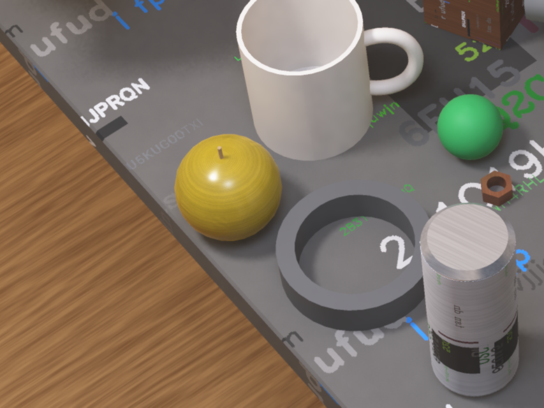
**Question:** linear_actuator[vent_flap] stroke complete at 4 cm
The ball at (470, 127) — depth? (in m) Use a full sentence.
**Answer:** Along the camera's viewing axis, the ball at (470, 127) is 1.24 metres out.

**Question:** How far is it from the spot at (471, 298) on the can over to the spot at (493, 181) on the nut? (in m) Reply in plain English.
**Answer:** Straight-line distance, the spot at (471, 298) on the can to the spot at (493, 181) on the nut: 0.193 metres.

